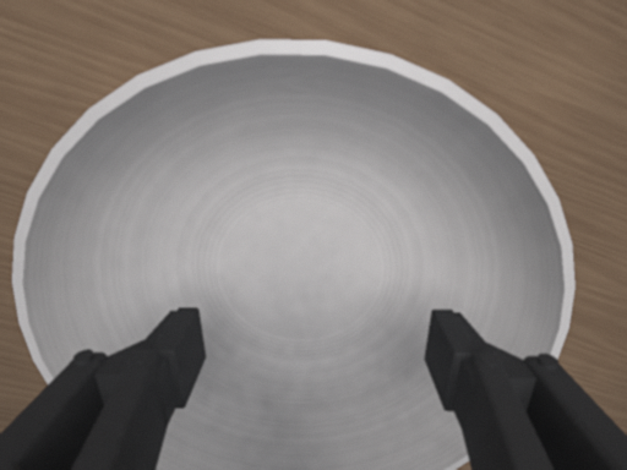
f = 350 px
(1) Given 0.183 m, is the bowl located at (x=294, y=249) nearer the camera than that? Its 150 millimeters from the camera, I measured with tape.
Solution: yes
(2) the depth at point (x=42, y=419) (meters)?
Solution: about 0.073 m
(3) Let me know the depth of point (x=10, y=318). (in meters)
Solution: about 0.168 m
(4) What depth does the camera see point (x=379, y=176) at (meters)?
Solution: about 0.132 m
